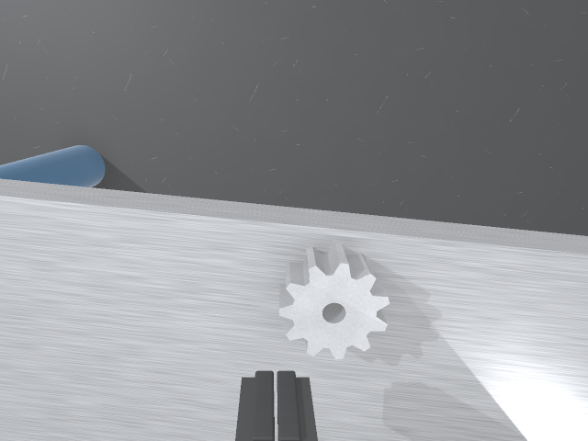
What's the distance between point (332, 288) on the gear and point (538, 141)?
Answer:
Approx. 82.8 cm.
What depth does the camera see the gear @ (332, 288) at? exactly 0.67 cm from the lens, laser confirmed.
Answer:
That 0.67 cm doesn't fit this picture. I'd estimate 14.8 cm.
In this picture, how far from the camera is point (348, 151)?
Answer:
Approx. 81.3 cm.
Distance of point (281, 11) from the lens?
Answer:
Approx. 73.1 cm.
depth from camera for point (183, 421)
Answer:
Approx. 19.1 cm.
